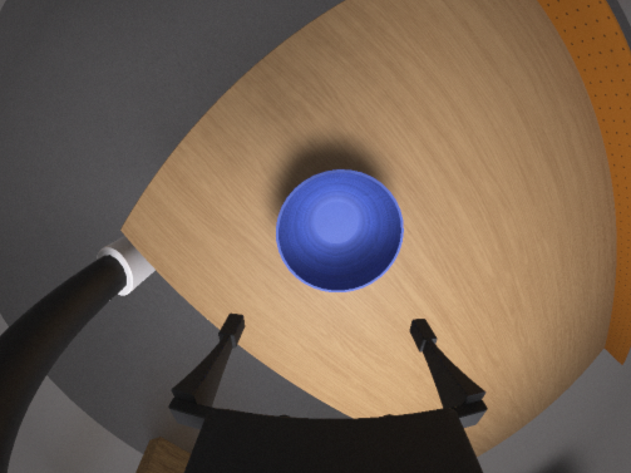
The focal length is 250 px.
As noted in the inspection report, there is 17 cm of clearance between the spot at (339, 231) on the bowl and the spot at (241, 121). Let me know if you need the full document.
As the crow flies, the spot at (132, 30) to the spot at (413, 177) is 138.7 cm.
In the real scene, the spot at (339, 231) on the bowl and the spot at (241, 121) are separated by 17 cm, point to point.
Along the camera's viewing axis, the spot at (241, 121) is 25.5 cm out.
